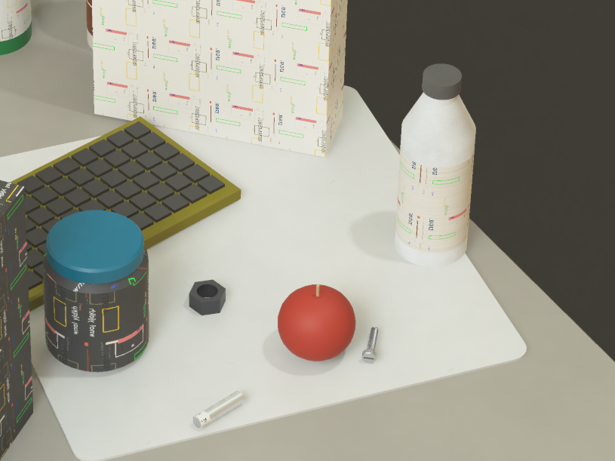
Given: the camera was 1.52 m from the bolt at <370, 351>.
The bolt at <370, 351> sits 1.52 m from the camera.
